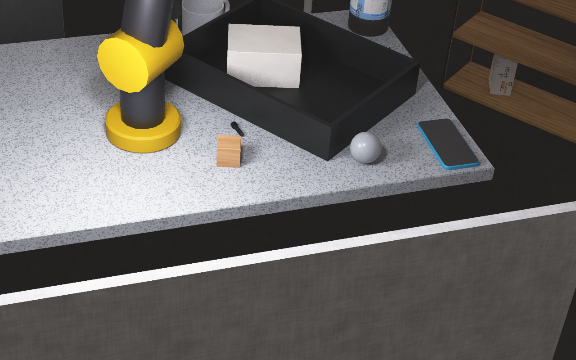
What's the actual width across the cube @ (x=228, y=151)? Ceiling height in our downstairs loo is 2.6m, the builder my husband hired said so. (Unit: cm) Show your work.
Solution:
Distance ≈ 183.1 cm
Edges: (216, 150), (240, 151)
Size in the image = √((240 − 216)² + (151 − 150)²) = 24 px
Focal length ≈ 1040 px
Physical size = distance × size in the image ÷ focal length = 183.1 × 24 ÷ 1040 = 4.2 cm
